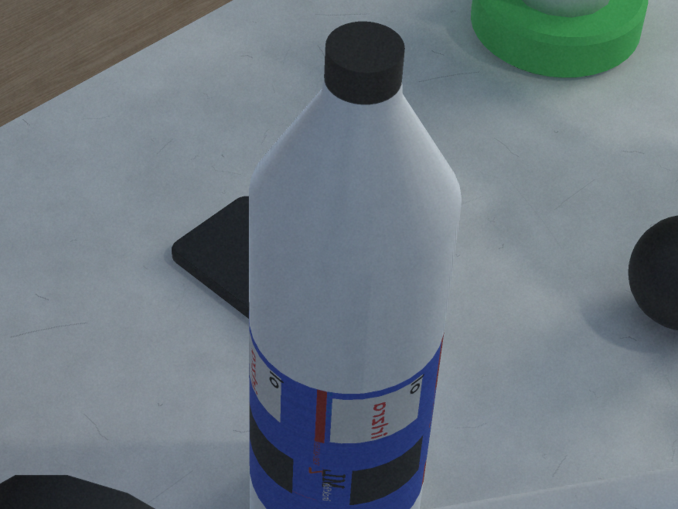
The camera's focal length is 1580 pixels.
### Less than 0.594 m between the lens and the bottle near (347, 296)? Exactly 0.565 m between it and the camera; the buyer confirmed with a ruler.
Yes

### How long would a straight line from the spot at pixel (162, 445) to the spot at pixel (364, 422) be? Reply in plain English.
Straight line: 0.165 m.

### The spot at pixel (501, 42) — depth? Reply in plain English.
0.944 m from the camera.

